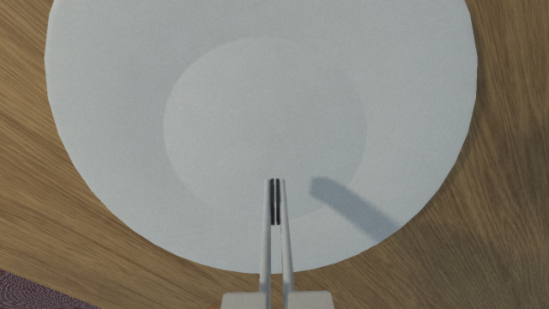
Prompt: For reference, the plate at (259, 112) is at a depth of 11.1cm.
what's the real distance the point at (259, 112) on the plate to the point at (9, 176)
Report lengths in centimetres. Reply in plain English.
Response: Straight line: 18.2cm.

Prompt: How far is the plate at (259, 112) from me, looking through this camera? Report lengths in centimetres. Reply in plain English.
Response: 11.1cm, going by the figure you gave.

